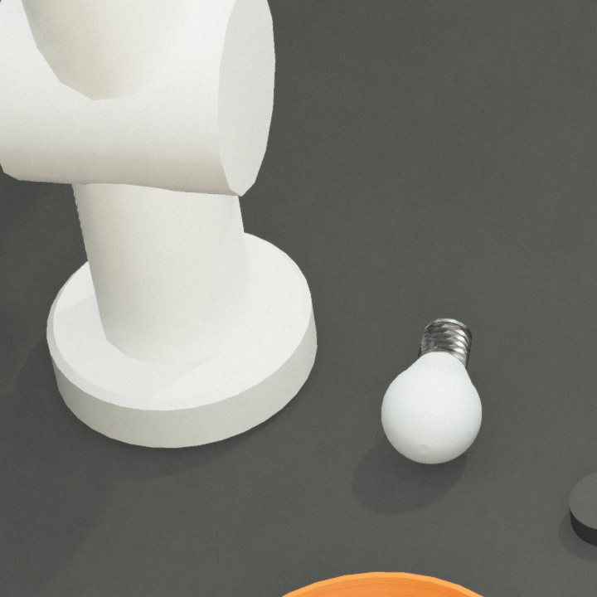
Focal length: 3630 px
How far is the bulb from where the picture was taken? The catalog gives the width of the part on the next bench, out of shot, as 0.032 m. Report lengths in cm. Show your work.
Actual span ≈ 4.5 cm
Opposite edges: (384, 398), (473, 386)
Span in the image = √((473 − 384)² + (398 − 386)²) = 90 px
Distance = focal length × actual span ÷ span in the image = 3630 × 4.5 ÷ 90 = 181.5 cm
